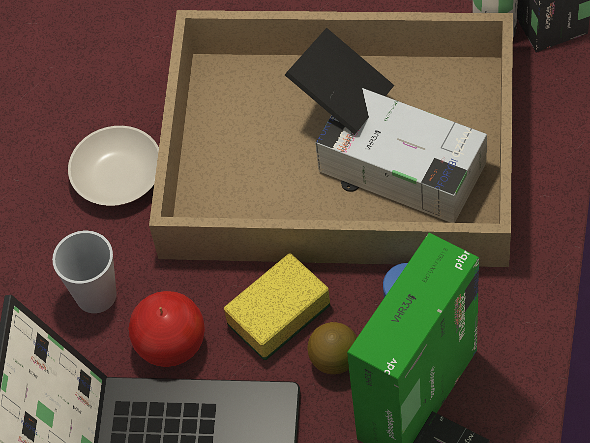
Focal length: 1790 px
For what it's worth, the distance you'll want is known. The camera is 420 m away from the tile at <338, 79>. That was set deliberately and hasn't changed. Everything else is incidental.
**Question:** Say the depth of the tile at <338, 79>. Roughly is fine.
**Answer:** 420 m can't be right. It looks like about 2.1 m.

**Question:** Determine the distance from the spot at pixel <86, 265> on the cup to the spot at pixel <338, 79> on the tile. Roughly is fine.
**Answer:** approximately 0.4 m

